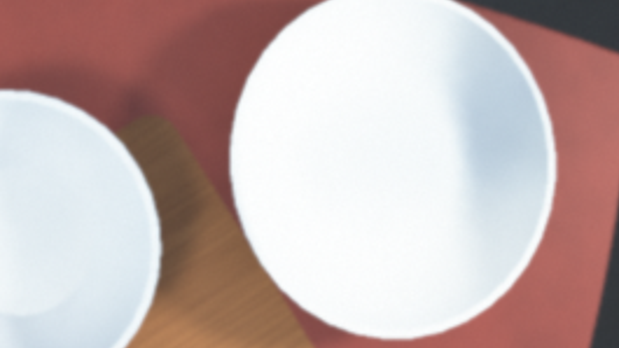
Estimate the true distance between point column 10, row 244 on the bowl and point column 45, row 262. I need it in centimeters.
1.7 cm
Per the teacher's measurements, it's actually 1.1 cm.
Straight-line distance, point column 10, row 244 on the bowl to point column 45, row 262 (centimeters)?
1.1 cm
